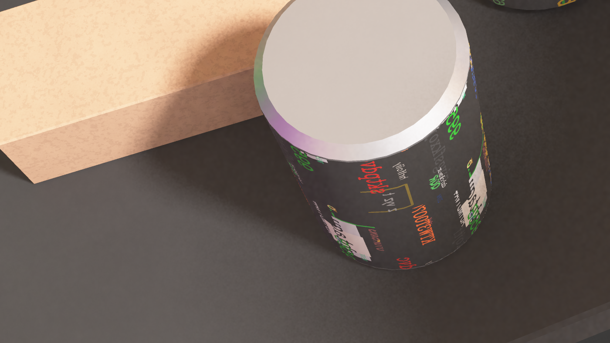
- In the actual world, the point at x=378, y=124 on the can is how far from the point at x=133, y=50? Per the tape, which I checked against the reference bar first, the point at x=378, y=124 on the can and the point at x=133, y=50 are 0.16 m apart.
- 0.16 m
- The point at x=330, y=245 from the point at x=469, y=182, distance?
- 0.078 m
